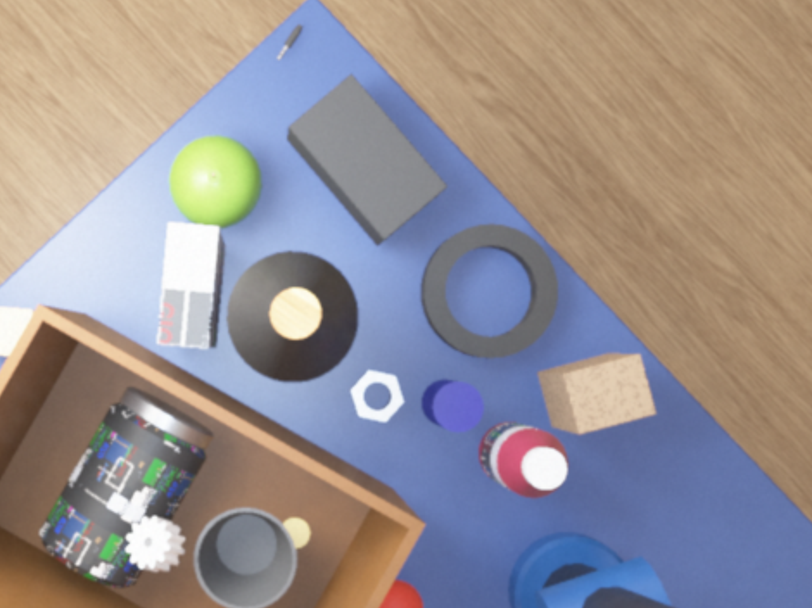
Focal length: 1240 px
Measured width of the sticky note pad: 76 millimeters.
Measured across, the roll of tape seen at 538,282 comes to 114 millimeters.
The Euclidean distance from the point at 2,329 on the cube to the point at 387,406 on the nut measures 325 millimeters.
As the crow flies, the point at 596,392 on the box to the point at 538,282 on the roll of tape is 117 millimeters.
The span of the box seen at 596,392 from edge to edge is 53 millimeters.
